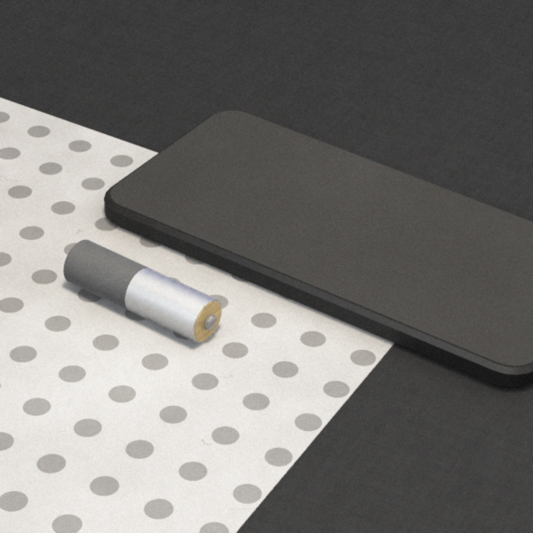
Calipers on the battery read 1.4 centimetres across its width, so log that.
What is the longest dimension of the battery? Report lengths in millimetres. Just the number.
54
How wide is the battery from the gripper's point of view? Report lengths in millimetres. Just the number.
14
